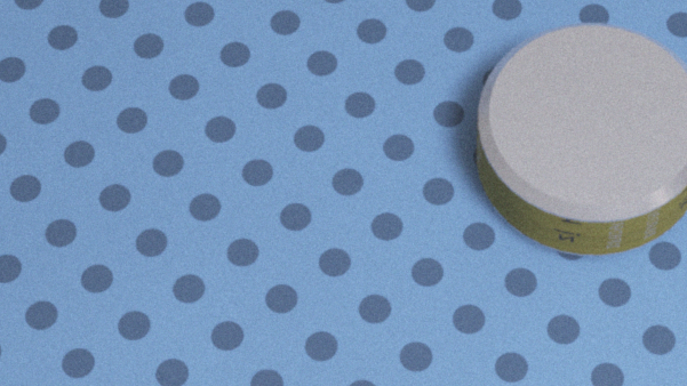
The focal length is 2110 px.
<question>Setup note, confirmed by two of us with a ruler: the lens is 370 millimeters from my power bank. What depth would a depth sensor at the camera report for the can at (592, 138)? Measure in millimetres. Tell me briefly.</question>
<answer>Estimated at 760 millimeters.</answer>
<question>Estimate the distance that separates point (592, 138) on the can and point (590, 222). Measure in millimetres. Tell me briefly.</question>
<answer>Looks like 32 millimeters.</answer>
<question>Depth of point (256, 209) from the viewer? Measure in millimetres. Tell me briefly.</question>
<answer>790 millimeters or so.</answer>
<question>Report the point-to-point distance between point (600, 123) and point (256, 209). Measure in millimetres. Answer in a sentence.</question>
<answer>My estimate is 133 millimeters.</answer>
